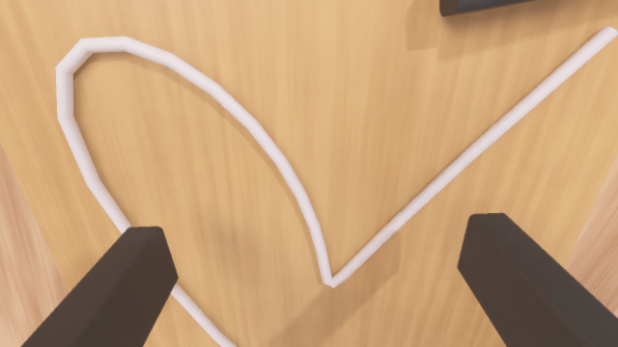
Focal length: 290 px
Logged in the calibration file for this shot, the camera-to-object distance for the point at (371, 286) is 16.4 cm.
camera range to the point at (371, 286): 16.4 cm
